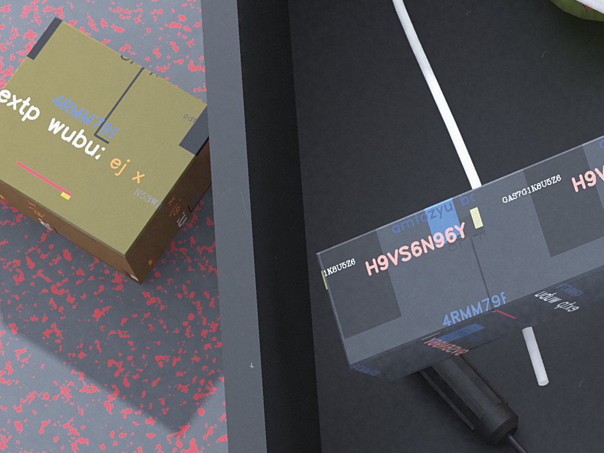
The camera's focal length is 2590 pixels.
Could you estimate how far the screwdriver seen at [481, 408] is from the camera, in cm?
approx. 98.1 cm

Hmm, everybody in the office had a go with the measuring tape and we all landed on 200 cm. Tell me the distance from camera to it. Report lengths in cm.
200 cm

